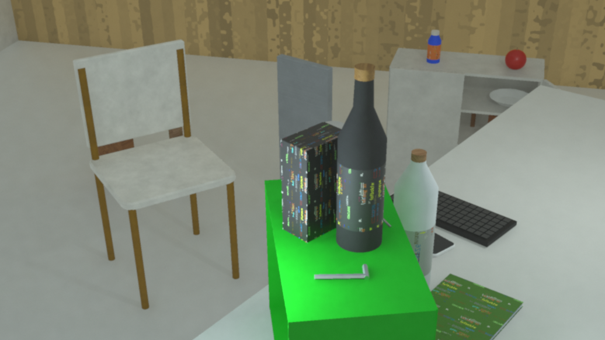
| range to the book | 164 cm. |
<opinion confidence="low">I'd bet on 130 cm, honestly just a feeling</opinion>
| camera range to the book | 164 cm. |
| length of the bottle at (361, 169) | 31 cm. |
